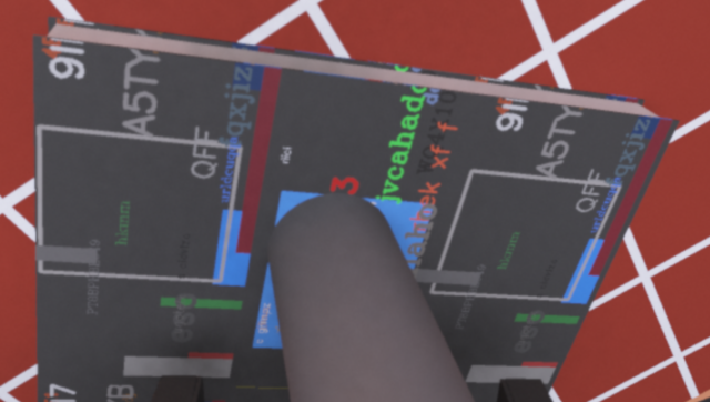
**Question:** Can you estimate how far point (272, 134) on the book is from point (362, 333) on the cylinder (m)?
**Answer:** 0.062

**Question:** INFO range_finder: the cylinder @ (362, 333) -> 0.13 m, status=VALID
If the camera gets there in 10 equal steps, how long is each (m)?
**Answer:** 0.013

